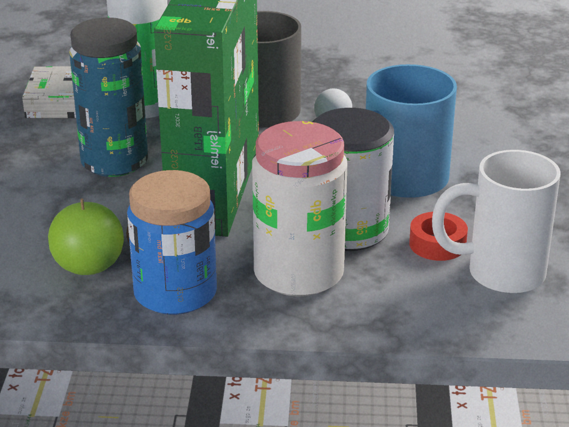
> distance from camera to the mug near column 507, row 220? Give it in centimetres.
The depth is 102.3cm.
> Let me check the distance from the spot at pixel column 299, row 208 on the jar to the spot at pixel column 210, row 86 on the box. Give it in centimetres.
13.7cm or so.
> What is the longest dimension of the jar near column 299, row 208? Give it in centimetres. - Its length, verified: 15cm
15cm.
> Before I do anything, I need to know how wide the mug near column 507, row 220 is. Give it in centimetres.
10.1cm
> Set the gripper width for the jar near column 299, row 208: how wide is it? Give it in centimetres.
7.8cm
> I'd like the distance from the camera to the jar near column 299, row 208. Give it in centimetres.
102.5cm.
